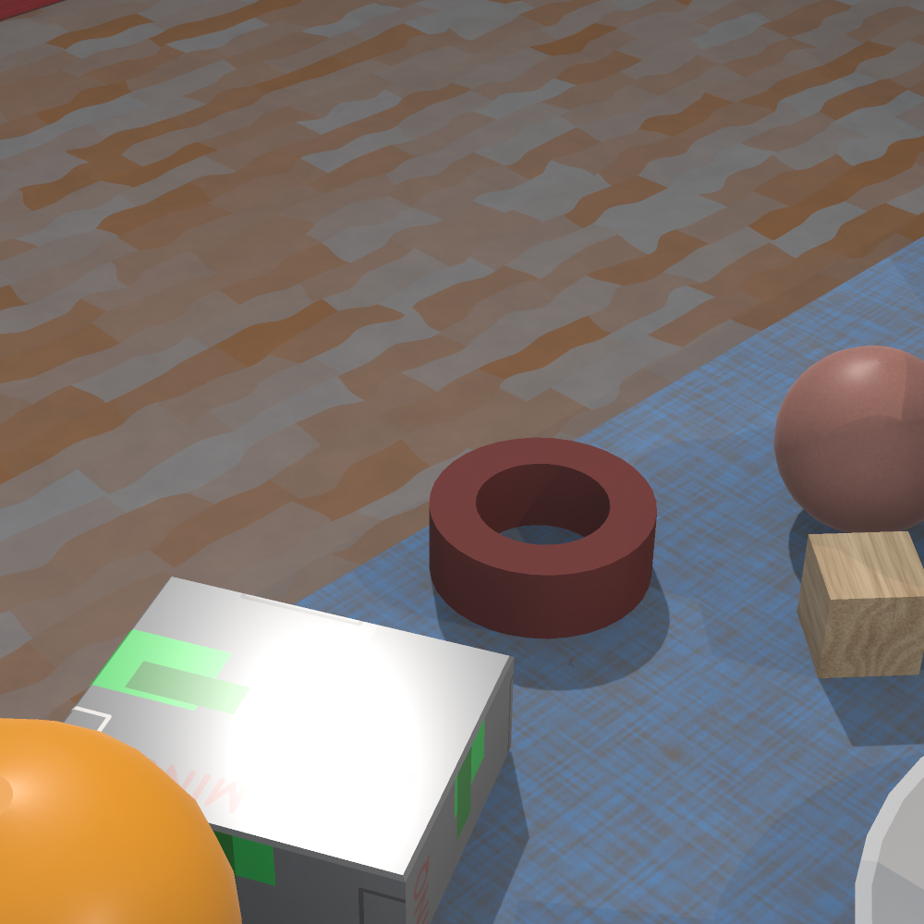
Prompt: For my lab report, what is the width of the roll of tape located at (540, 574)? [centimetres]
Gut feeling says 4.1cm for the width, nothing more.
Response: 5.3

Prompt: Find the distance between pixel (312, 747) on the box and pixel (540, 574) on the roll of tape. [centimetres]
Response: 8

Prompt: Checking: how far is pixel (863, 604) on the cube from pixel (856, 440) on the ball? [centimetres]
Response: 4.5

